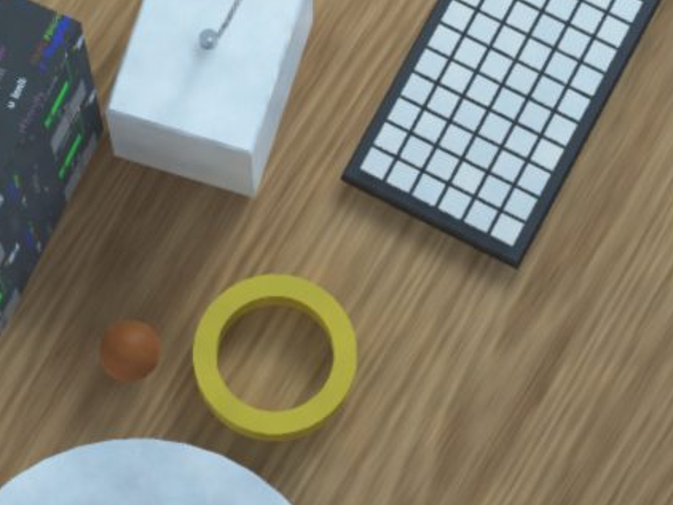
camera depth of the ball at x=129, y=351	2.32 metres.
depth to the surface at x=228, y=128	2.28 metres.
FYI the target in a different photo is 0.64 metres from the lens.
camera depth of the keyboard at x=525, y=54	2.39 metres.
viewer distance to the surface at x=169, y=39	2.3 metres.
